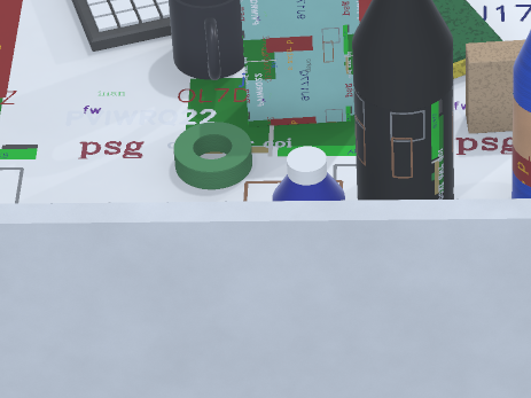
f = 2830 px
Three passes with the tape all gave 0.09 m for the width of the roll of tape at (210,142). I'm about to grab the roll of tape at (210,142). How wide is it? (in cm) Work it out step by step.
Physical span = 9.0 cm (as stated)
There's nothing to calculate: the width is 9.0 cm.
